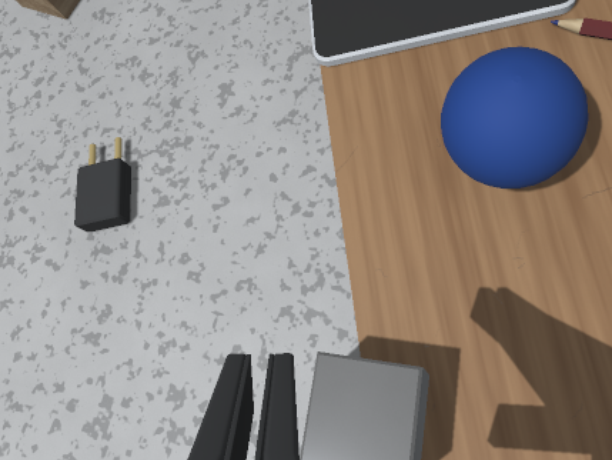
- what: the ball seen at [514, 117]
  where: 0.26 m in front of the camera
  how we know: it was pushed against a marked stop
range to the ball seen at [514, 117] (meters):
0.26
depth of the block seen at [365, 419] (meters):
0.253
